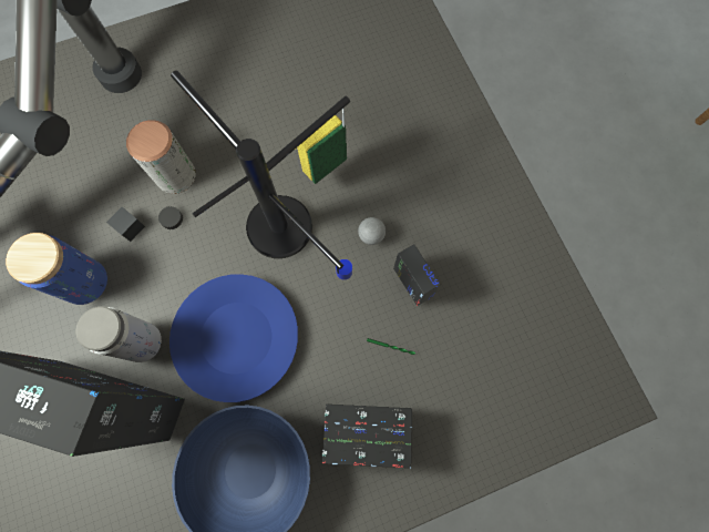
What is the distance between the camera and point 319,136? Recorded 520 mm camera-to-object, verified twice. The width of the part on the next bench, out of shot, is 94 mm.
It's 520 mm away.
